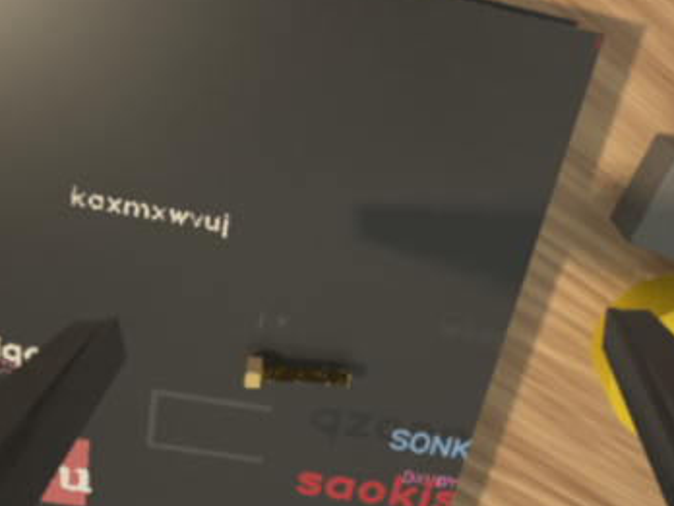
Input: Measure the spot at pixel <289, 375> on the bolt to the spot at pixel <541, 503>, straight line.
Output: 4.5 inches
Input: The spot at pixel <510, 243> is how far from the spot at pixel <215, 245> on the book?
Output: 2.9 inches
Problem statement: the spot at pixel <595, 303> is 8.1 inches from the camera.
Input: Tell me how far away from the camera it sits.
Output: 8.1 inches
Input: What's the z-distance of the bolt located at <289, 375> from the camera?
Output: 7.4 inches
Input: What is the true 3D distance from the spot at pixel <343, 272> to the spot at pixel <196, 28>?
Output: 2.7 inches
